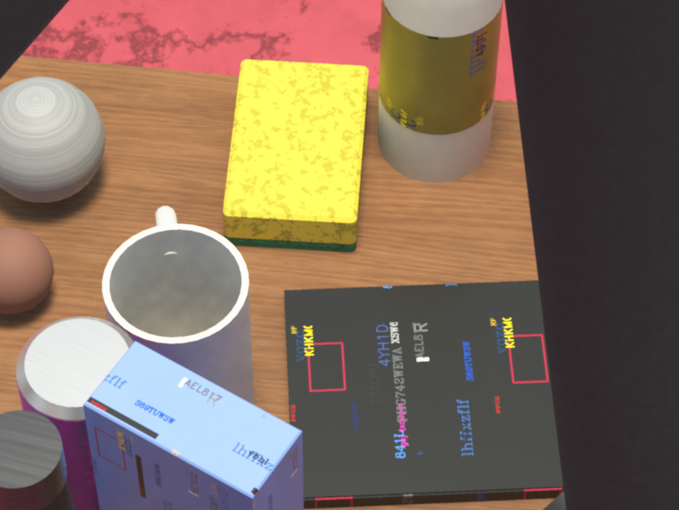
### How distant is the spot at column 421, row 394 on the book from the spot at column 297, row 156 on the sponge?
0.148m.

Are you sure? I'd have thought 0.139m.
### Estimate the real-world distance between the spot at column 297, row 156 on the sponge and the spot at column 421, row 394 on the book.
0.148m.

